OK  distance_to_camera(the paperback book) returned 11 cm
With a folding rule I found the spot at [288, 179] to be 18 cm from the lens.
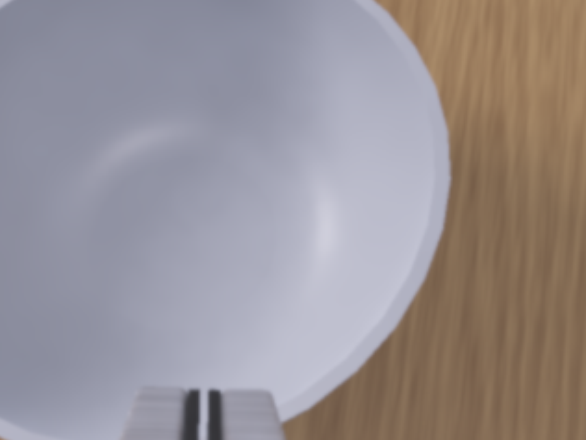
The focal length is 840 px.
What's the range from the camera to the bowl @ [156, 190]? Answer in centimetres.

It's 18.2 cm away.

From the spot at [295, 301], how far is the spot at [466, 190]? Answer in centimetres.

Straight line: 4.4 cm.

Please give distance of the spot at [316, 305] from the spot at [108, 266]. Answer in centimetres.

Straight line: 4.6 cm.

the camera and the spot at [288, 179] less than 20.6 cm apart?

yep

